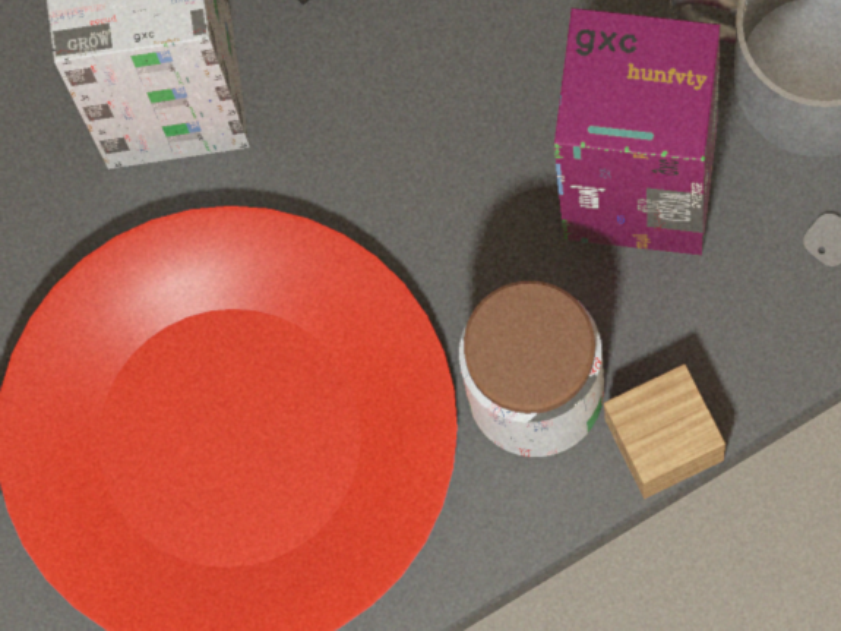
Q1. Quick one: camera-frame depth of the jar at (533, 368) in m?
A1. 2.14

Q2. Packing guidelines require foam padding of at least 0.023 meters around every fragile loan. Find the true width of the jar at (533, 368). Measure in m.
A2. 0.07

